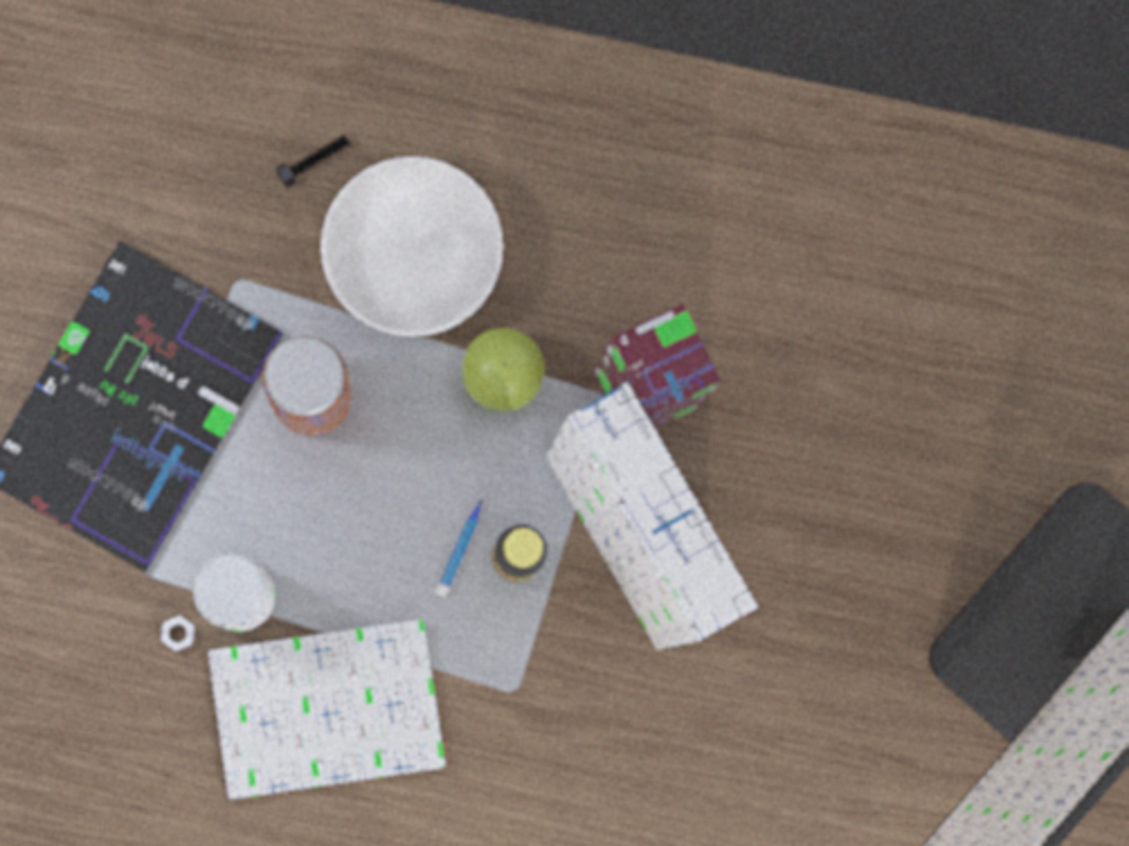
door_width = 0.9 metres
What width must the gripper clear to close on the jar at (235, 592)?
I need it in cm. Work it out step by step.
Distance ≈ 203.0 cm
Edges: (194, 591), (273, 591)
Apparent size = 273 - 194 = 79 px
Focal length ≈ 2490 px
Actual size = distance * apparent size / focal length = 203.0 * 79 / 2490 = 6.4 cm
